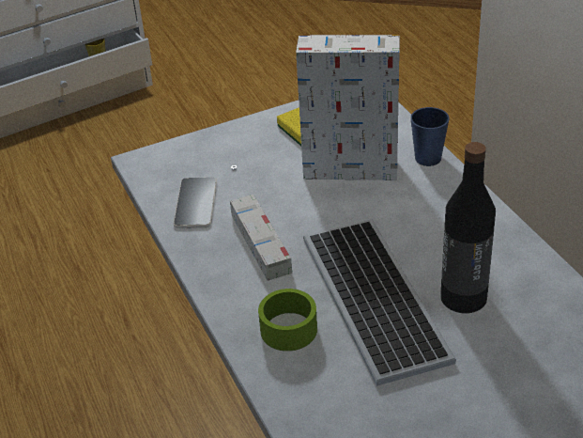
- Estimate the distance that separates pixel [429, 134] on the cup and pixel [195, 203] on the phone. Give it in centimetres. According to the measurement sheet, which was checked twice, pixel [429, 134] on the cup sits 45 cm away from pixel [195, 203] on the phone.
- 45 cm
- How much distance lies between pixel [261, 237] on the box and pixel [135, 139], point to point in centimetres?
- 205 cm
